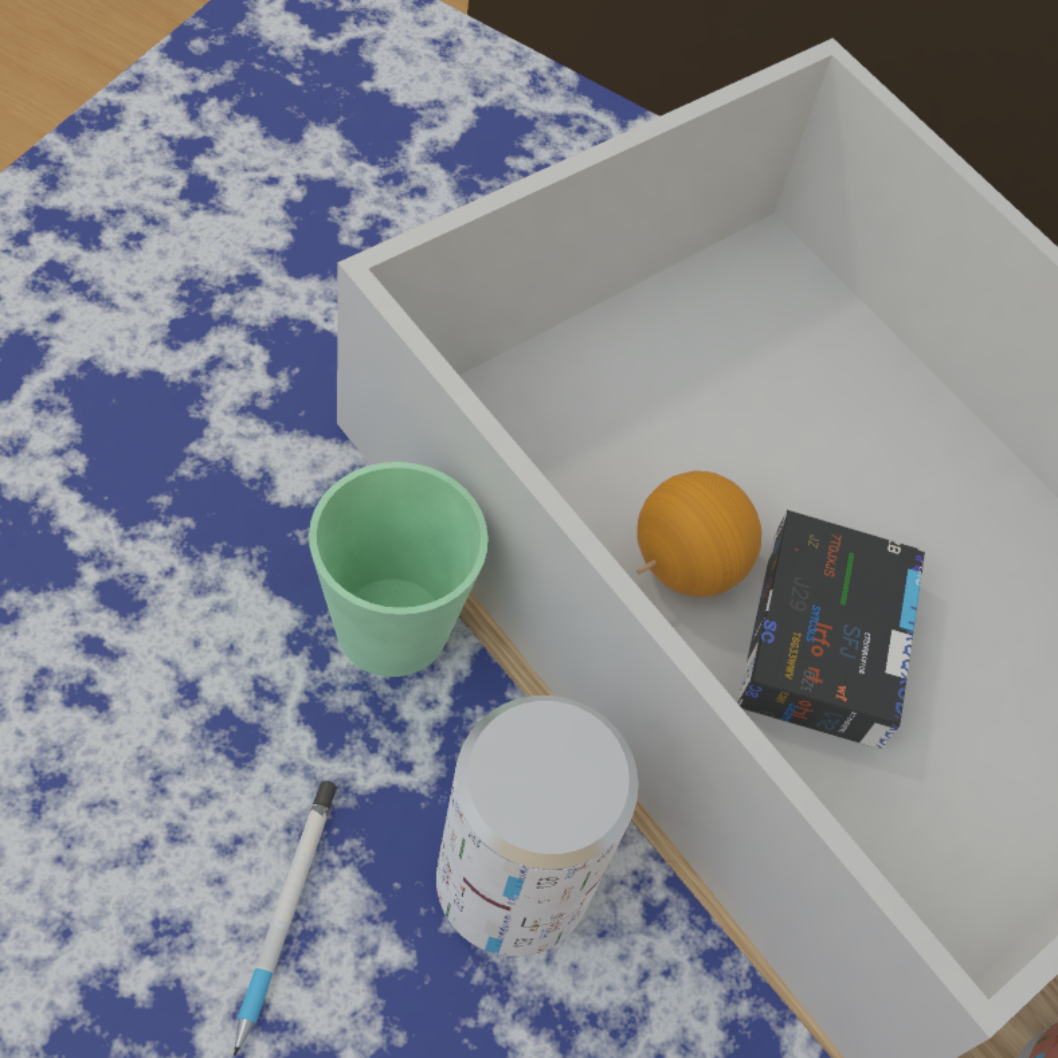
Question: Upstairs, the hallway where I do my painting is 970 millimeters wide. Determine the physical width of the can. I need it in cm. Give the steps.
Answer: Distance from the camera: about 51.5 cm
Endpoints: (452, 786), (608, 864)
Size in pixels = sqrt((608 - 452)^2 + (864 - 786)^2) = 174 px
Focal length: about 1460 px
Real size = distance from the camera * size in pixels / focal length = 51.5 * 174 / 1460 = 6.1 cm
